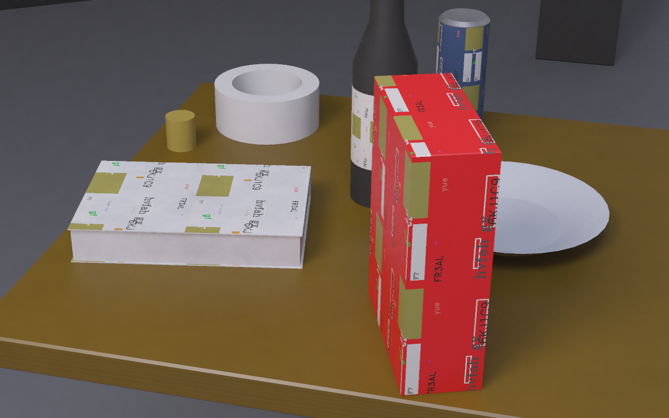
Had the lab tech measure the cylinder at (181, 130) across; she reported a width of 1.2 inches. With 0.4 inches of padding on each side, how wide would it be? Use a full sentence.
That would be 2 inches.
